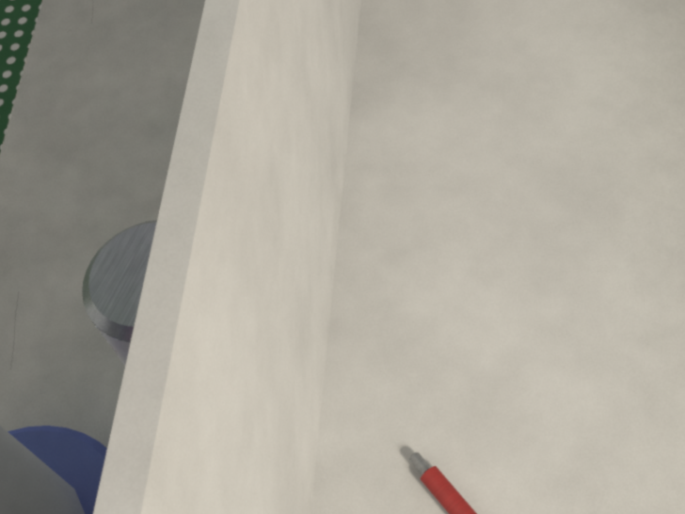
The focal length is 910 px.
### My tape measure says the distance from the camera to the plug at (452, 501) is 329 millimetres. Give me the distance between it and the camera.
329 millimetres

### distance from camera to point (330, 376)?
369 millimetres

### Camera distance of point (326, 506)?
341 millimetres

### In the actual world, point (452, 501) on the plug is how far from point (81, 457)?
137 millimetres

